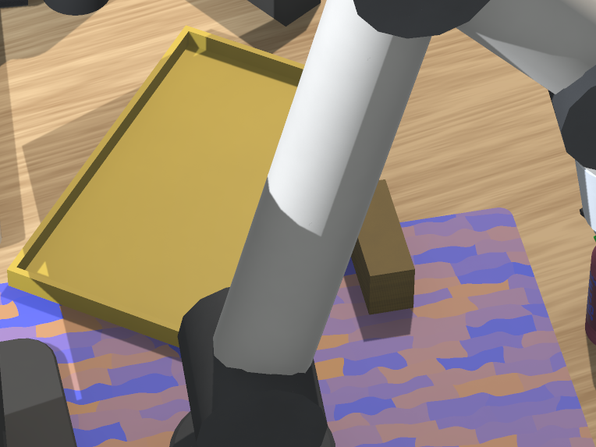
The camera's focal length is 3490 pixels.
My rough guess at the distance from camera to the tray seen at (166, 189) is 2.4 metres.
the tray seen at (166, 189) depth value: 2.82 metres.
